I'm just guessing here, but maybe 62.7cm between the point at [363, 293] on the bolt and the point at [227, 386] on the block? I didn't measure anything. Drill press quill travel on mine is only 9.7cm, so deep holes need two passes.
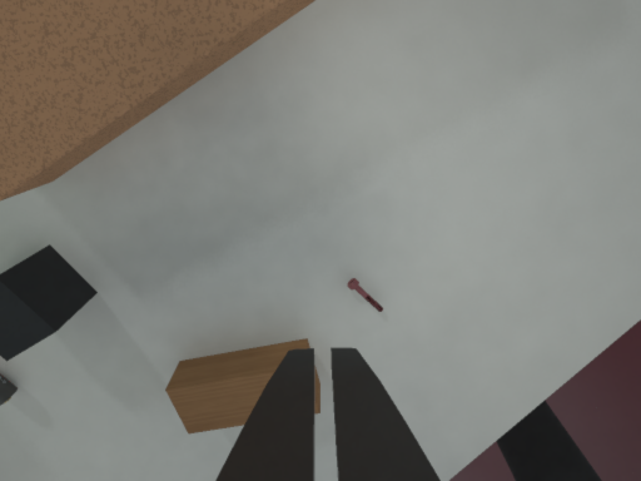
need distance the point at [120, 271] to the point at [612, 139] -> roughly 22.7cm
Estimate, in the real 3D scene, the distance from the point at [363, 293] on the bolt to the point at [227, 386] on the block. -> roughly 8.1cm
